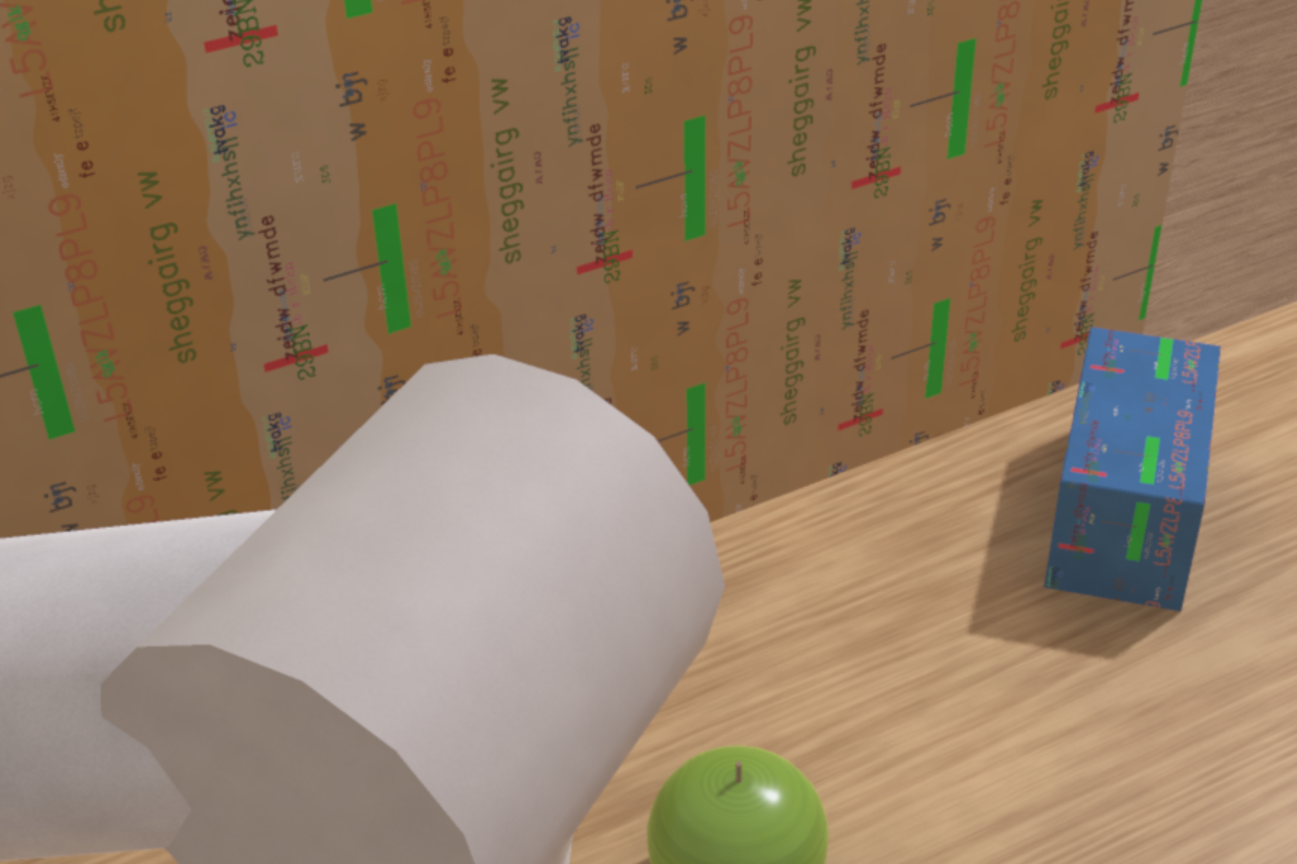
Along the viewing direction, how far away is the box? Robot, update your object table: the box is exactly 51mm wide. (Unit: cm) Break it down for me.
Physical span = 5.1 cm (from the question)
Edge pixels: (1066, 456), (1205, 479)
Span in pixels = √((1205 − 1066)² + (479 − 456)²) = 141 px
Focal length ≈ 1890 px
Distance from the camera = focal length × physical span / span in pixels = 1890 × 5.1 / 141 = 68.4 cm
